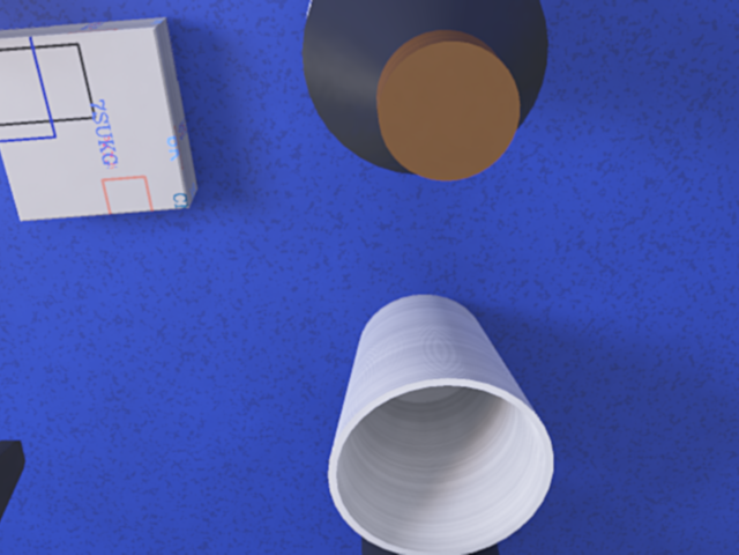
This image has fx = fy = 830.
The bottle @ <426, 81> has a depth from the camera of 17 cm.
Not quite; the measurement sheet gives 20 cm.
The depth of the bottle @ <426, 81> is 20 cm.
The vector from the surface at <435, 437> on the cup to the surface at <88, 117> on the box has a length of 25 cm.
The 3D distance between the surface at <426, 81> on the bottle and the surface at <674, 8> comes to 26 cm.
